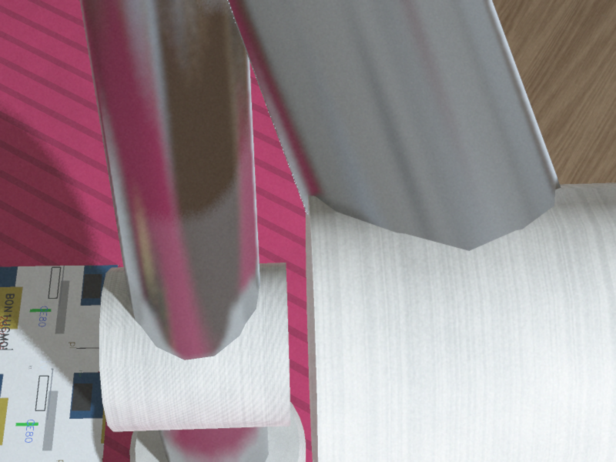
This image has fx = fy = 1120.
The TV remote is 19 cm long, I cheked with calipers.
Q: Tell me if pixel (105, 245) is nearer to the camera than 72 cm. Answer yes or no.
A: No.
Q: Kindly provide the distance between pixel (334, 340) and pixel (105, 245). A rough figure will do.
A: 61 cm.
